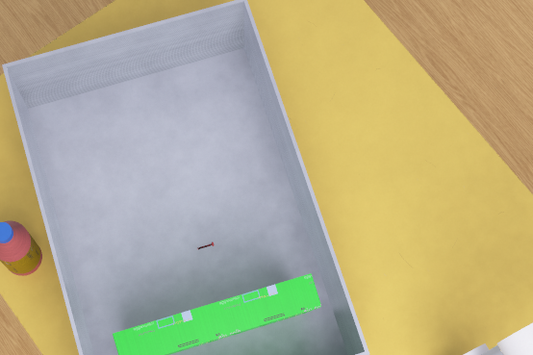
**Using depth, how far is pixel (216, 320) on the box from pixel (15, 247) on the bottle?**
Roughly 35cm.

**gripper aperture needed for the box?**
Roughly 5cm.

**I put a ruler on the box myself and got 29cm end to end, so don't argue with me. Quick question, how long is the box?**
29cm.

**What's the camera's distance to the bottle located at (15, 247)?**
Roughly 151cm.

